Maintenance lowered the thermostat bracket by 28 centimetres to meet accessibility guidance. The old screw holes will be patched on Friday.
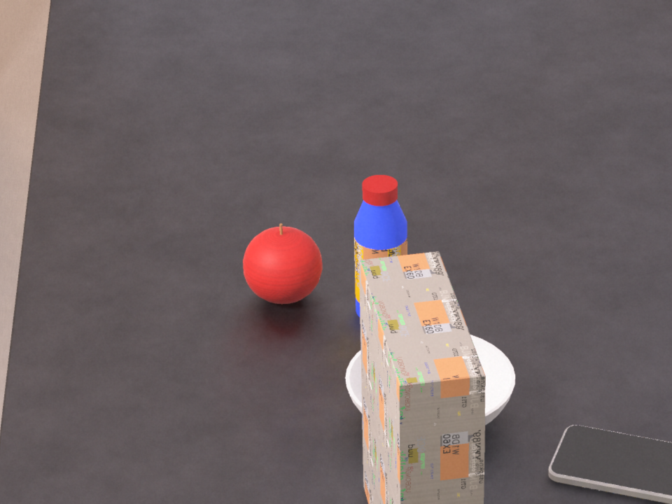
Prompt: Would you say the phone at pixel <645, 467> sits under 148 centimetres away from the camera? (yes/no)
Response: no

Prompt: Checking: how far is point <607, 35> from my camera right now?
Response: 245 centimetres

